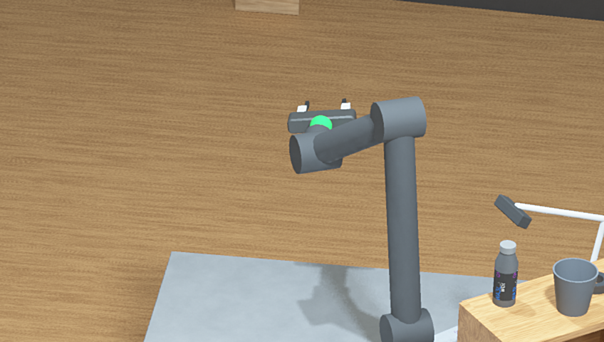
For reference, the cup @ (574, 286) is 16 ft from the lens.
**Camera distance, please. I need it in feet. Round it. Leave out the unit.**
16

